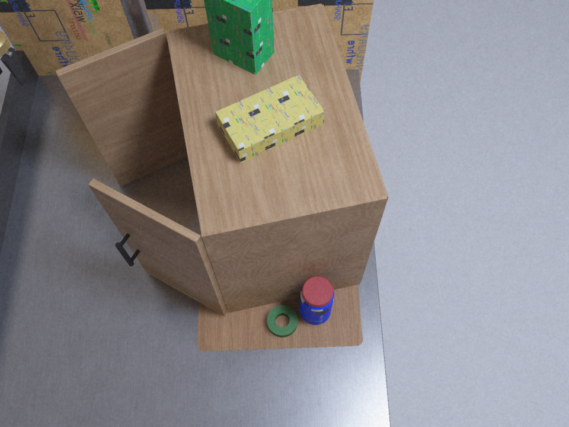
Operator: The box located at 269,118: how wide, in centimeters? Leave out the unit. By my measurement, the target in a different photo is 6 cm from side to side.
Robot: 10
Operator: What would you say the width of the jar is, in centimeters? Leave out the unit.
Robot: 7
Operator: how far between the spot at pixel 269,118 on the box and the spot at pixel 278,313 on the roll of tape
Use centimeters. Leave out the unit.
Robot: 50
